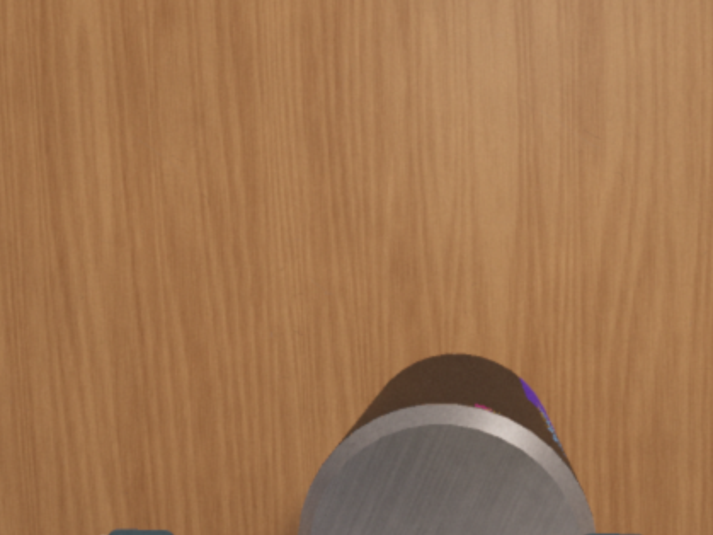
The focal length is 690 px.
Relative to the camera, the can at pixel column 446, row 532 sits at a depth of 16 centimetres.
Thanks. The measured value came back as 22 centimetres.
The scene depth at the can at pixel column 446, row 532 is 22 centimetres.
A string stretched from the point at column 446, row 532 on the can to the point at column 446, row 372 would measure 8.8 centimetres.
